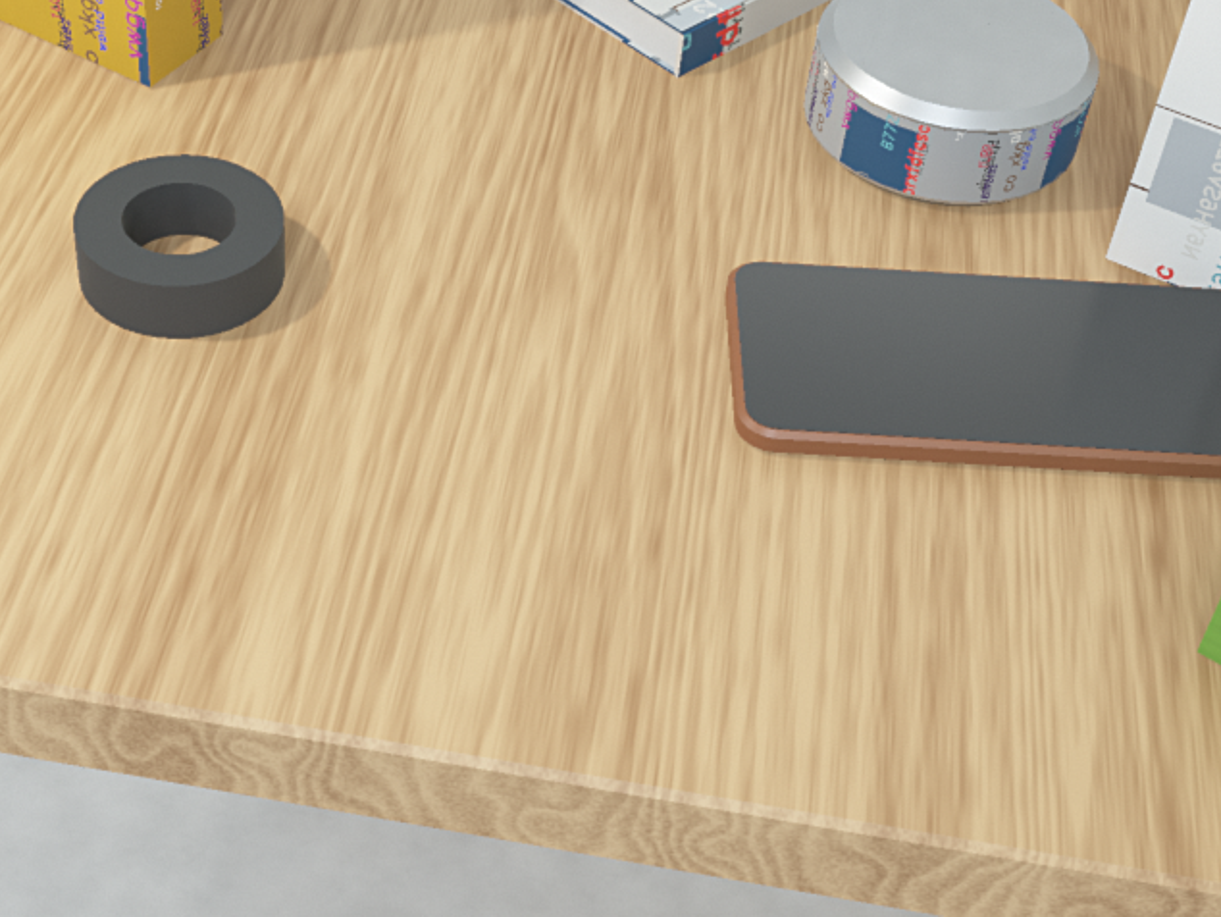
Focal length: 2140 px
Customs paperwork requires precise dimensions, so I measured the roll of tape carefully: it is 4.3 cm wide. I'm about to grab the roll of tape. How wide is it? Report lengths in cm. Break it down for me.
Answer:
Physical size = 4.3 cm (from the question)
So the width is 4.3 cm.
